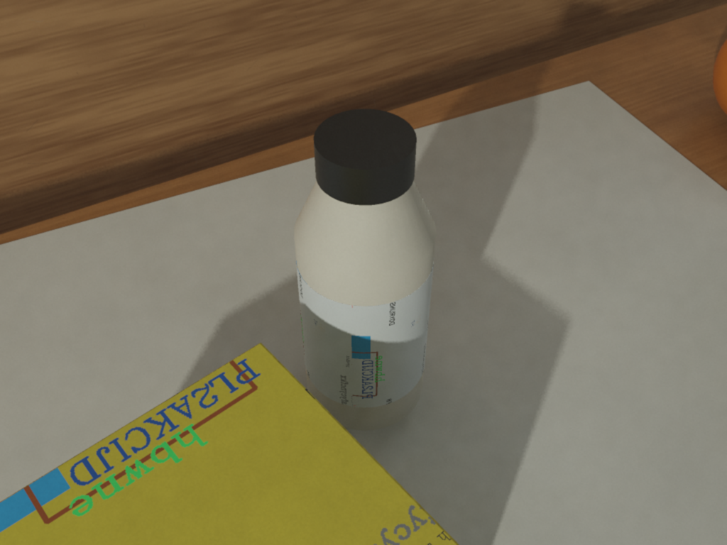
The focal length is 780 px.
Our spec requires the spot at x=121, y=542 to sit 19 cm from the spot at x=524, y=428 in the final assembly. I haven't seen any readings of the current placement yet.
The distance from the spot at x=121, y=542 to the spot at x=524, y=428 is 16 cm.
